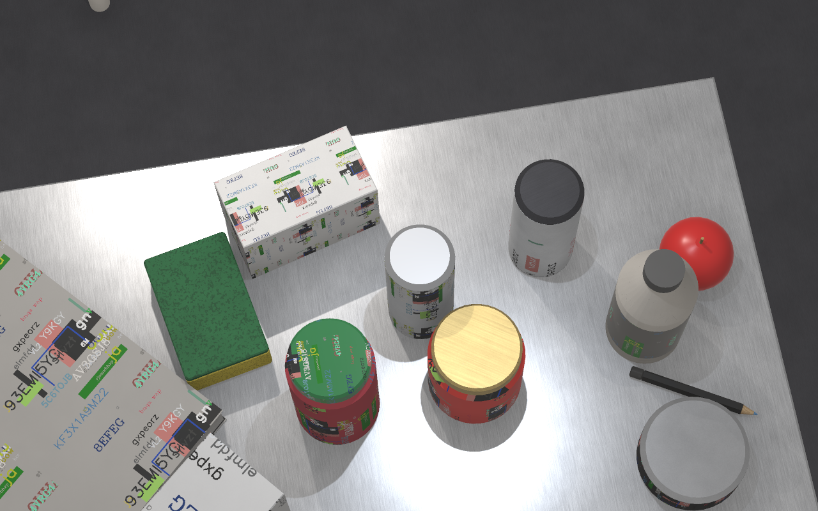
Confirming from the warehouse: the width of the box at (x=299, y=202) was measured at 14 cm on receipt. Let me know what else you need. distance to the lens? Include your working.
Real span ≈ 14.0 cm (as stated)
Endpoints: (230, 231), (368, 171)
Span in pixels = sqrt((368 - 230)^2 + (231 - 171)^2) = 150 px
Focal length ≈ 1870 px
Distance = focal length * real span / span in pixels = 1870 * 14.0 / 150 = 174.5 cm
